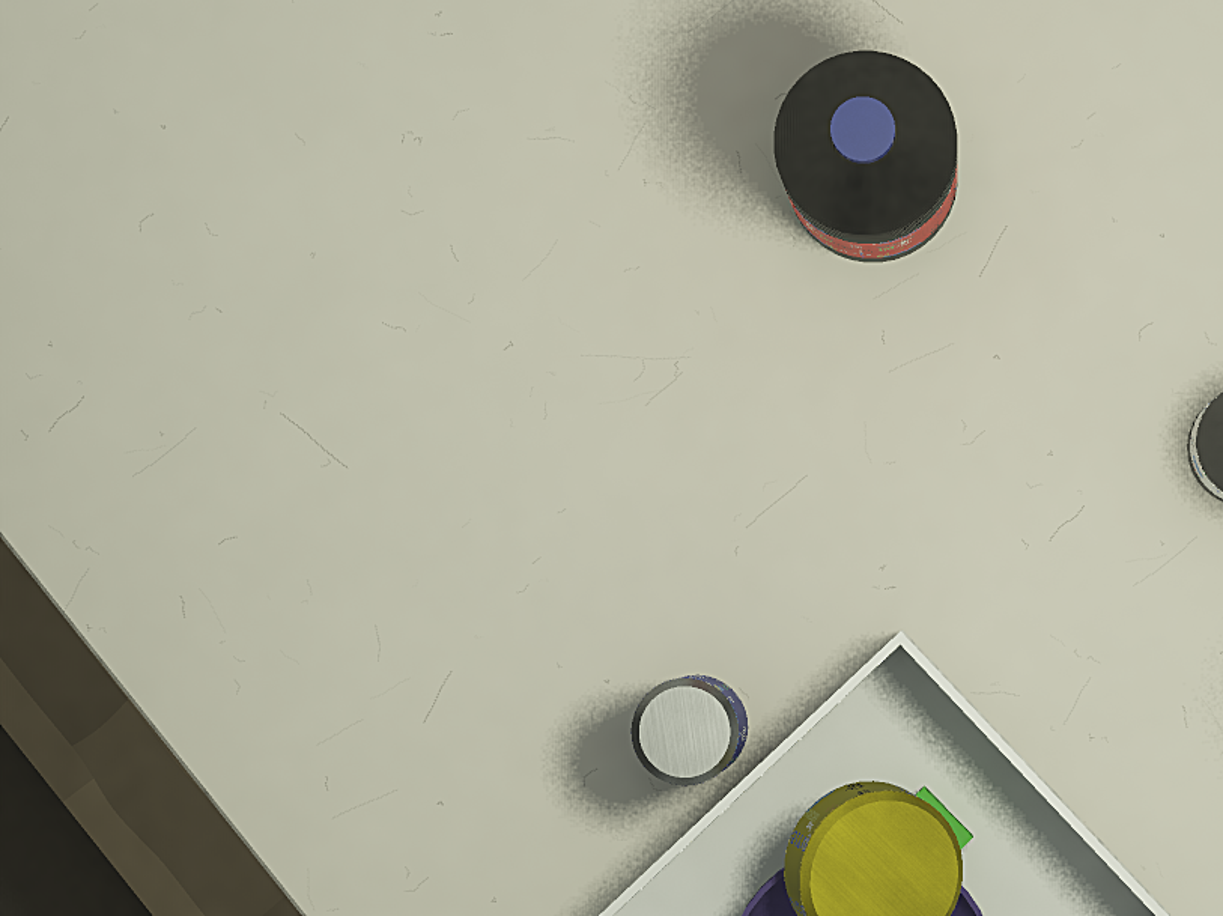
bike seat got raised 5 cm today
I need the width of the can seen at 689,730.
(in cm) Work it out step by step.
Depth ≈ 287.4 cm
Edge pixels: (632, 730), (746, 730)
Apparent size = 746 - 632 = 114 px
Focal length ≈ 5840 px
Physical size = depth · apparent size / focal length = 287.4 · 114 / 5840 = 5.6 cm
